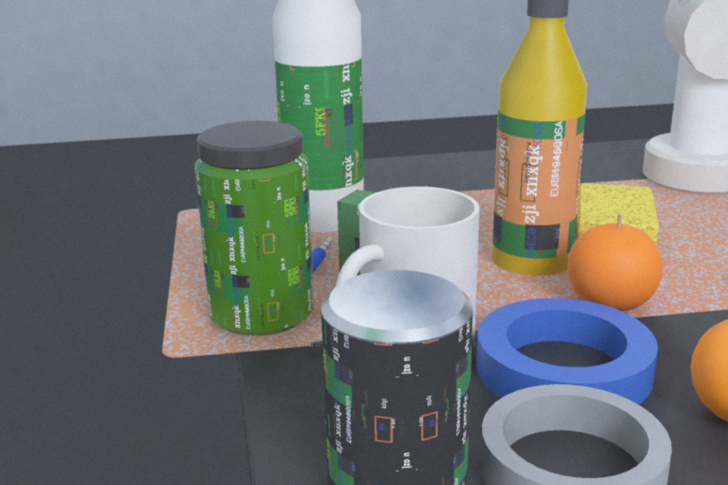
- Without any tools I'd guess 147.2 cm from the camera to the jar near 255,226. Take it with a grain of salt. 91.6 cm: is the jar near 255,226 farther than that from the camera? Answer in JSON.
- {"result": false}
